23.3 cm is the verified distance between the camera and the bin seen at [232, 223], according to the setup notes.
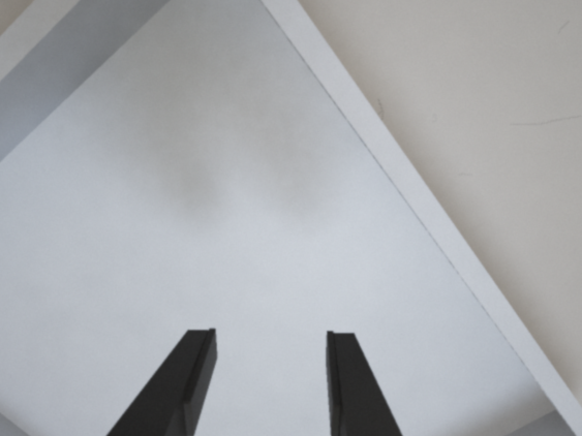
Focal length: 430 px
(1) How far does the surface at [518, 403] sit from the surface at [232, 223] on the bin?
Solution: 21.4 cm.
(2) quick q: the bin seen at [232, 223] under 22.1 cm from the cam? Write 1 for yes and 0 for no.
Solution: 0
